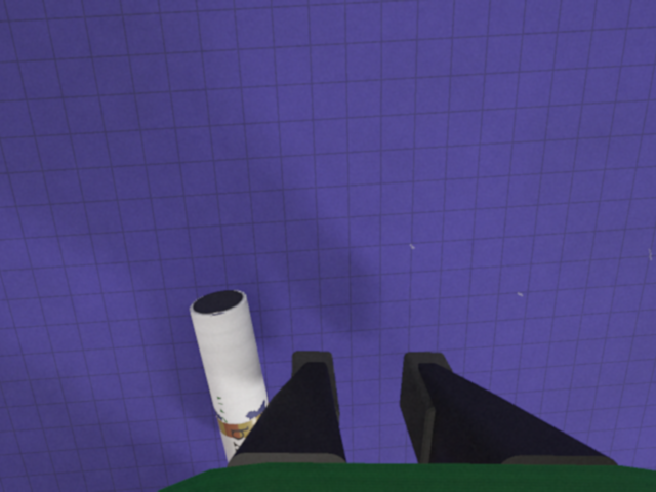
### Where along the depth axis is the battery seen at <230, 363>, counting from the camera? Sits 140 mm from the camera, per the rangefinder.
140 mm

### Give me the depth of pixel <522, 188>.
152 mm

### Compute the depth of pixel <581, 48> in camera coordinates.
140 mm

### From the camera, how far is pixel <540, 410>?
181 mm

